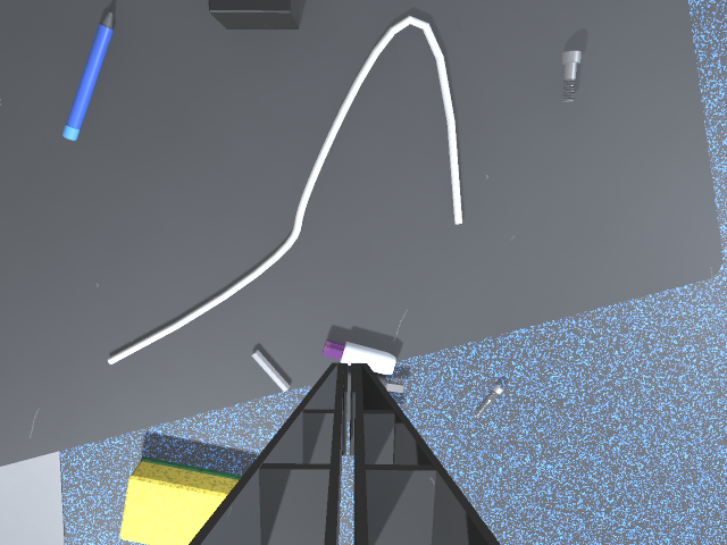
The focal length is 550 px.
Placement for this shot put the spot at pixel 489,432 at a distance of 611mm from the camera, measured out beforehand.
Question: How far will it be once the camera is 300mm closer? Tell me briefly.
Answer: That comes to 311mm.

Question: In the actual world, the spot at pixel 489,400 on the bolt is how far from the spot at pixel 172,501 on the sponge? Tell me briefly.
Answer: Straight line: 353mm.

